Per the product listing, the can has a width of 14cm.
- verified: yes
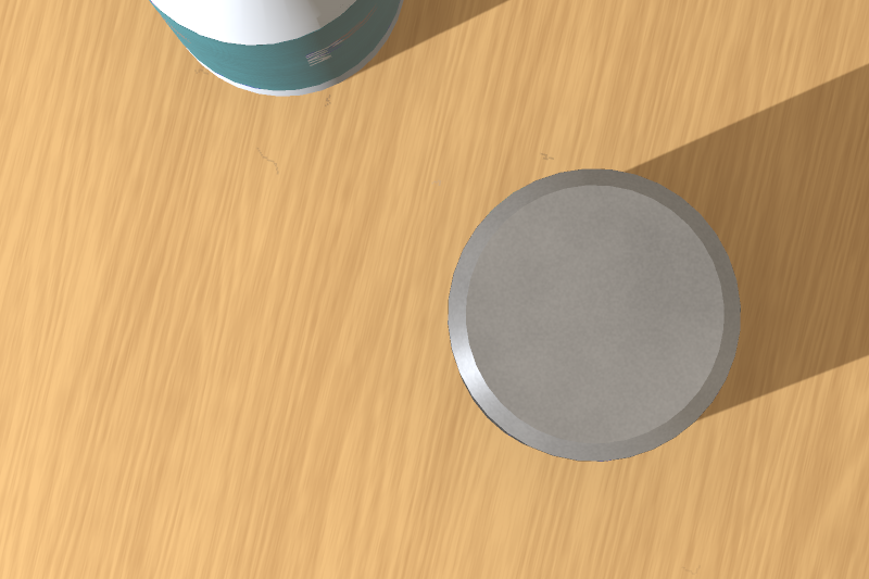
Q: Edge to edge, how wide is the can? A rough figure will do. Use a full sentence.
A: Edge to edge, the can spans 14cm.
